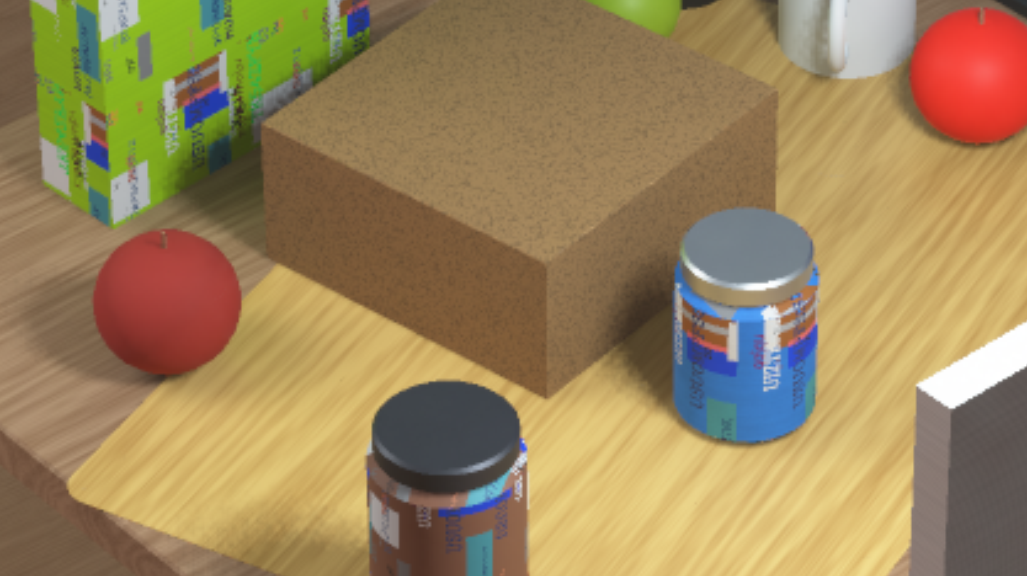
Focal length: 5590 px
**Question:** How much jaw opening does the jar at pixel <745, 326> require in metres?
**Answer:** 0.07 metres

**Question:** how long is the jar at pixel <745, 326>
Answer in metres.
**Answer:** 0.12 metres

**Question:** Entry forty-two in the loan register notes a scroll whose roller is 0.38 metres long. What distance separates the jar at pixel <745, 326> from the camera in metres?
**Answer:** 2.87 metres

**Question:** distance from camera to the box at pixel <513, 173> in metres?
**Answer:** 2.96 metres

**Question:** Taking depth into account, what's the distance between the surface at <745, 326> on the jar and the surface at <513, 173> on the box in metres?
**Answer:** 0.17 metres

